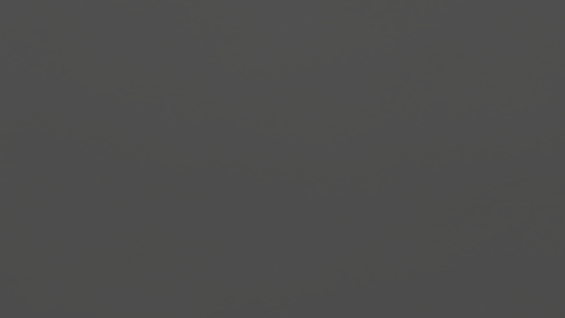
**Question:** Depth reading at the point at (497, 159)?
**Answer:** 24.3 centimeters

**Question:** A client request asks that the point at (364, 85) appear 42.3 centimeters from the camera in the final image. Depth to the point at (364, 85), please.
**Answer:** 23.1 centimeters

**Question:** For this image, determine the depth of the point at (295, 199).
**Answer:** 24.8 centimeters

